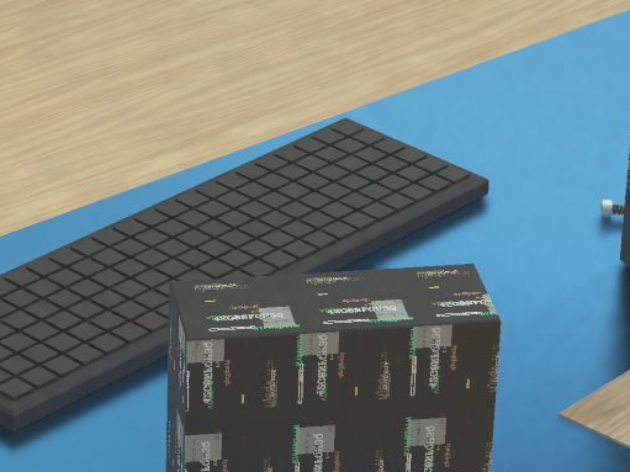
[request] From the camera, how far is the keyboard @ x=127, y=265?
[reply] Approximately 2.08 meters
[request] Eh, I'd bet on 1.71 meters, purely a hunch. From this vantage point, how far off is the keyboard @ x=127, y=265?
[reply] Approximately 2.08 meters
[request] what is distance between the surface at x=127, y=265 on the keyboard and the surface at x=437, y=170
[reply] Approximately 0.25 meters
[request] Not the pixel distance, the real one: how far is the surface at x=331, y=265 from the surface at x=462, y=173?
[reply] Approximately 0.15 meters
